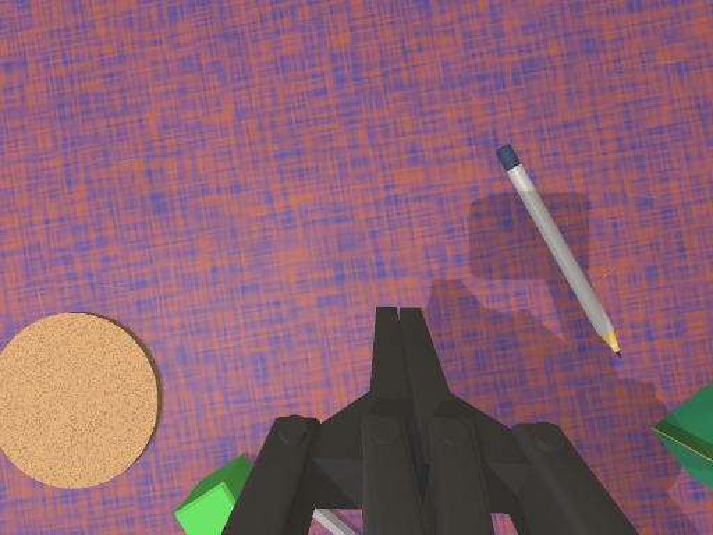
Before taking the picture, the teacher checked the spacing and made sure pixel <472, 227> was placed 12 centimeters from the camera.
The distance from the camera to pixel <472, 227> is 12 centimeters.
